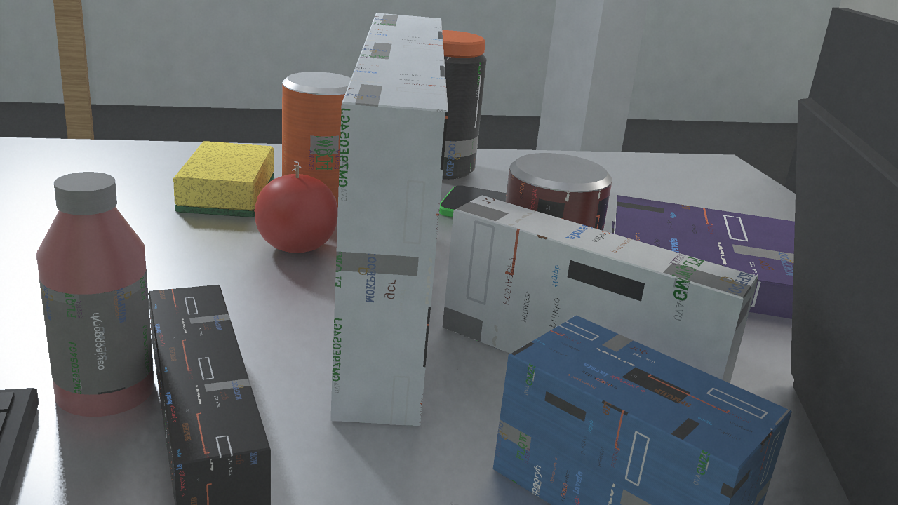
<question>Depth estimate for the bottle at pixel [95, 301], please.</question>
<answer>The camera is 44.2 centimeters from the bottle at pixel [95, 301].</answer>
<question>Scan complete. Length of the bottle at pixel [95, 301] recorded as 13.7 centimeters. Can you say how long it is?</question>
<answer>13.7 centimeters.</answer>
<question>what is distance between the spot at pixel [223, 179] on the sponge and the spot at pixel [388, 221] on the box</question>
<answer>34.8 centimeters</answer>
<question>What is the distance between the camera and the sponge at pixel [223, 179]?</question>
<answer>That's 73.6 centimeters.</answer>
